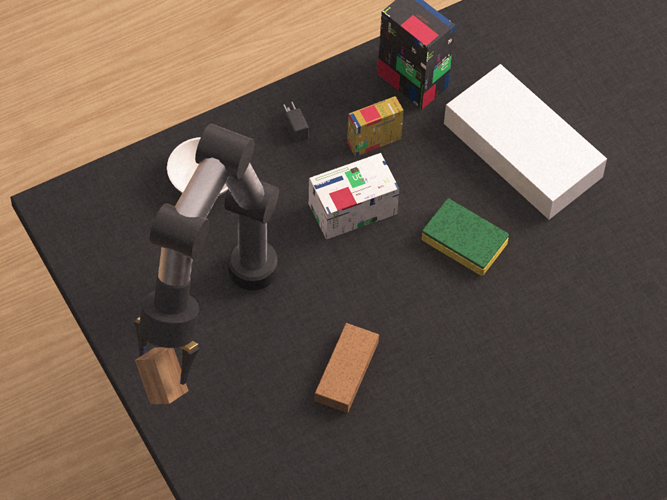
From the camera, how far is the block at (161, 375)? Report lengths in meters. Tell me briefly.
2.99 m.
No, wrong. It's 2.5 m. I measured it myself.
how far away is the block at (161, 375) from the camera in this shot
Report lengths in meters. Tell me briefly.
The camera is 2.5 m from the block at (161, 375).
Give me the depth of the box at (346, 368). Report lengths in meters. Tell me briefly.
2.68 m.
